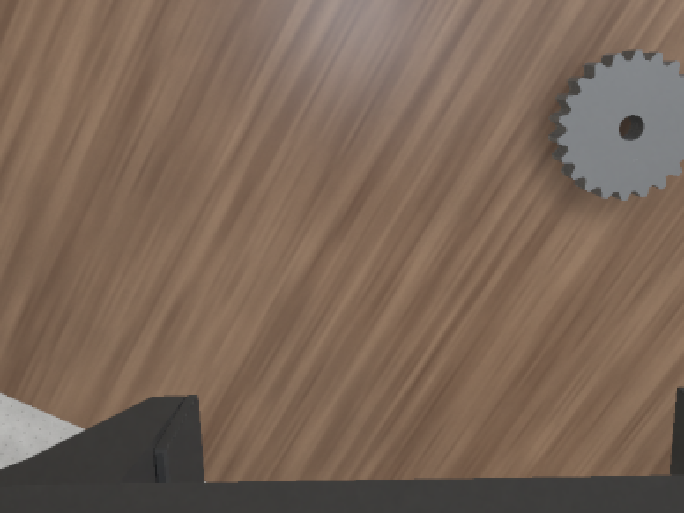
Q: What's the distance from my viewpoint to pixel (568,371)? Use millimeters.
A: 254 millimeters.
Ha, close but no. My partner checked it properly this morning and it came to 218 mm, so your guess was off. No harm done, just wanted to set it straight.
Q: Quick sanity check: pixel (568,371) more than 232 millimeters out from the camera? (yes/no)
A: No.
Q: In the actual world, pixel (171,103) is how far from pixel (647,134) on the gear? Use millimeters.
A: 150 millimeters.
